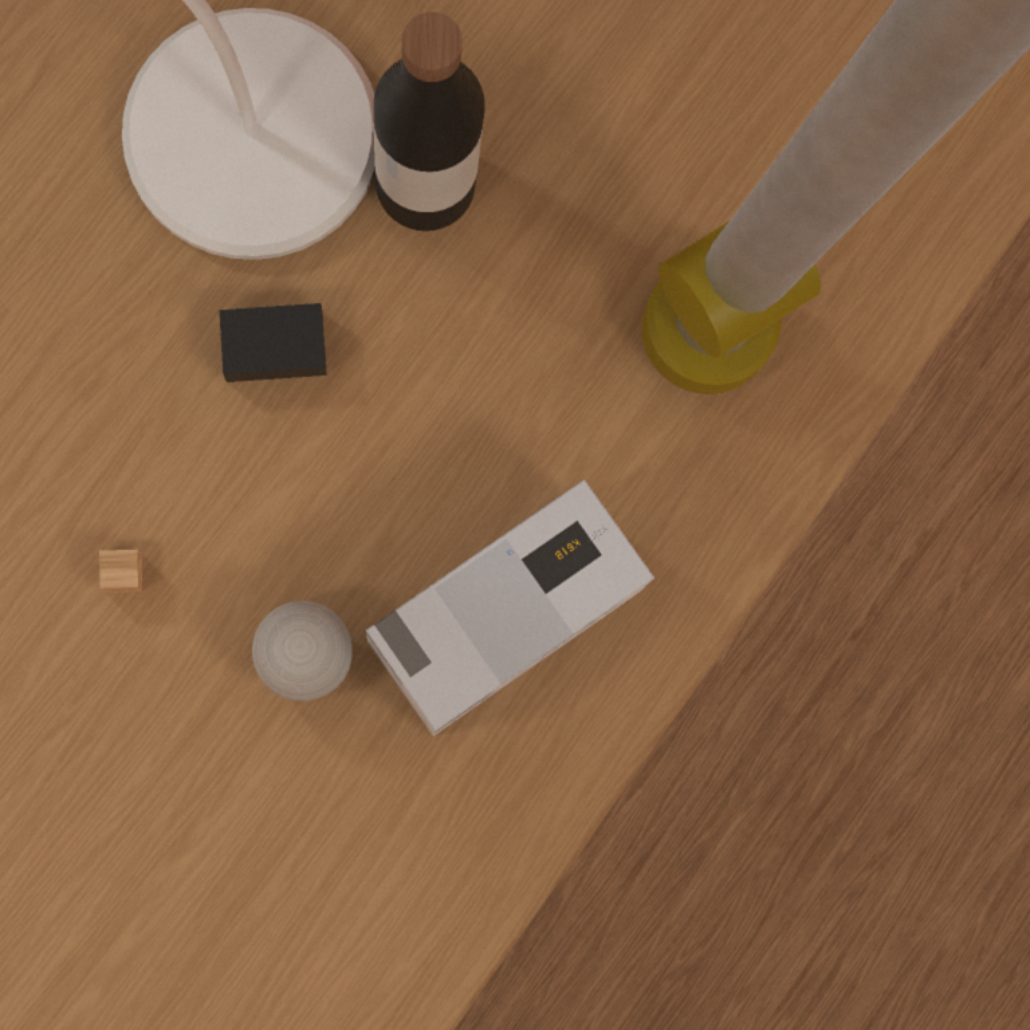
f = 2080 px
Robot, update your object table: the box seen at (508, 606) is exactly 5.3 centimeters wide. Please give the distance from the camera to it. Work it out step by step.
Actual size: about 5.3 cm (from the question)
Edges: (473, 555), (544, 658)
Size in the image = sqrt((544 - 473)^2 + (658 - 555)^2) = 125 px
Distance = focal length * actual size / size in the image = 2080 * 5.3 / 125 = 88.2 cm
